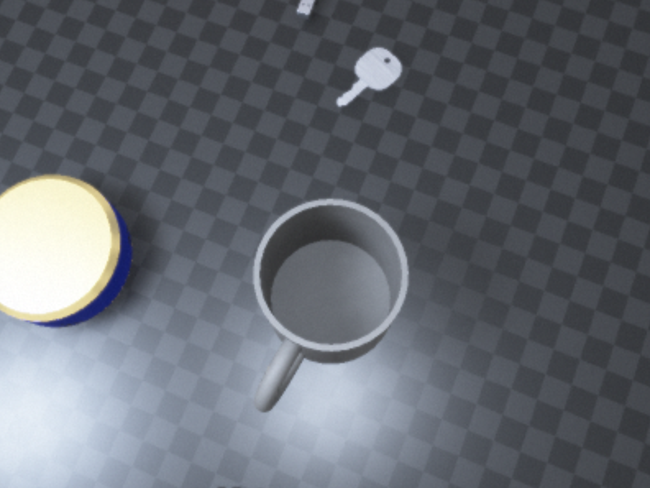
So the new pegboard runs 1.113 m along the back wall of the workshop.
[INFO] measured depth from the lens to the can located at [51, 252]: 0.403 m.
